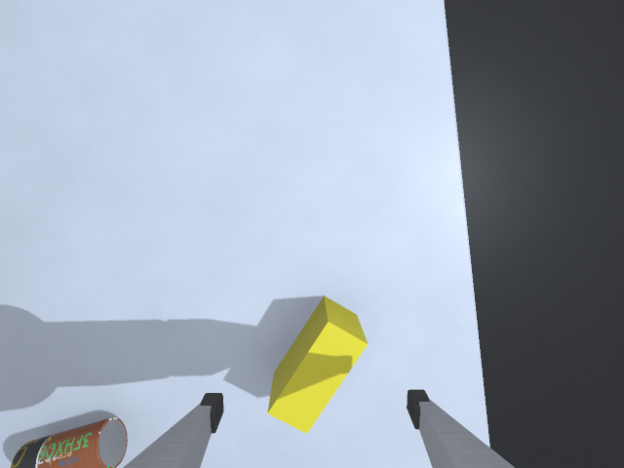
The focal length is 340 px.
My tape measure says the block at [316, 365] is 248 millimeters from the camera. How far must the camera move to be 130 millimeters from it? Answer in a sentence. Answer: It works out to 118 millimeters.
